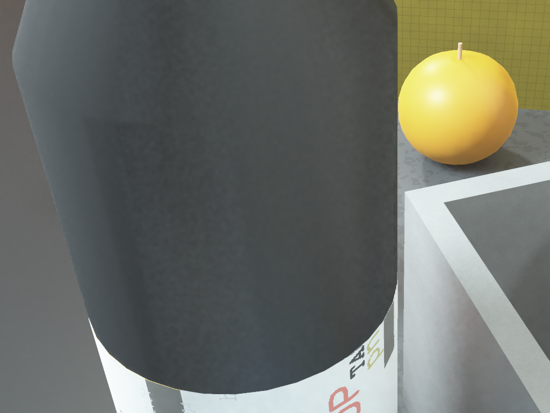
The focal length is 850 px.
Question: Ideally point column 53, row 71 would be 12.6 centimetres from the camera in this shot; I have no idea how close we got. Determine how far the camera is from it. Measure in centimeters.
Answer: 17 centimetres

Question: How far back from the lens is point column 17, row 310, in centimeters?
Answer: 145 centimetres

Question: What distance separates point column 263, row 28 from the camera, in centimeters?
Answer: 16.1 centimetres

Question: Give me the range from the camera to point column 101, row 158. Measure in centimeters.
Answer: 17.2 centimetres

